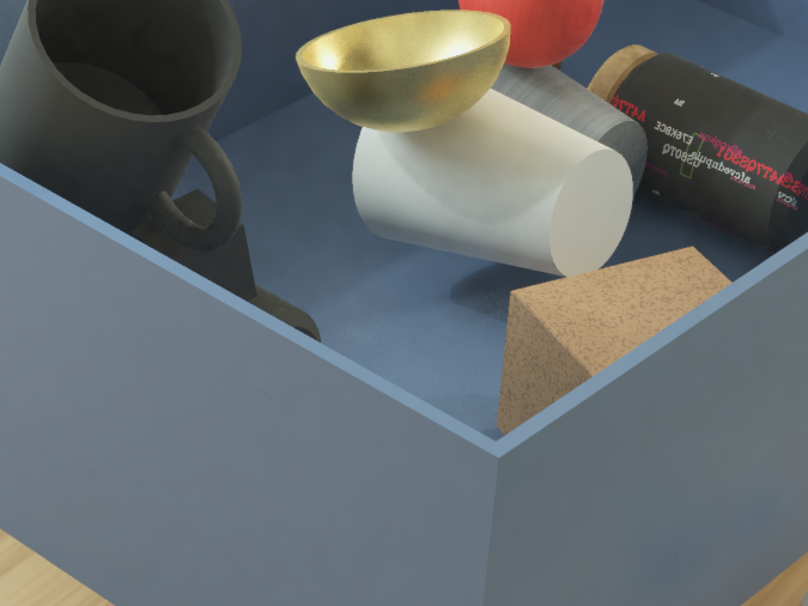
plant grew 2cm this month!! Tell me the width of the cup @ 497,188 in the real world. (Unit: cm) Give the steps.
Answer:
Distance from the camera ≈ 118.9 cm
Endpoints: (476, 256), (510, 98)
Apparent size = √((510 - 476)² + (256 - 98)²) = 162 px
Focal length ≈ 2690 px
Real size = distance from the camera · apparent size / focal length = 118.9 · 162 / 2690 = 7.2 cm
